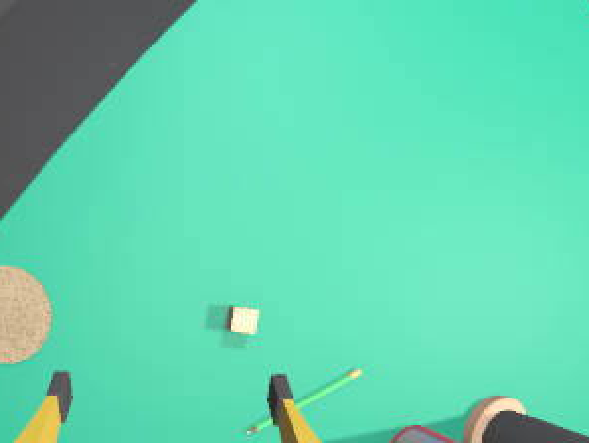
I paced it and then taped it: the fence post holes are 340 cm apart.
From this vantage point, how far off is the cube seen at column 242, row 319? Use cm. 43.3 cm
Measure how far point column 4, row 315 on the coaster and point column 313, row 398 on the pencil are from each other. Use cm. 29.9 cm
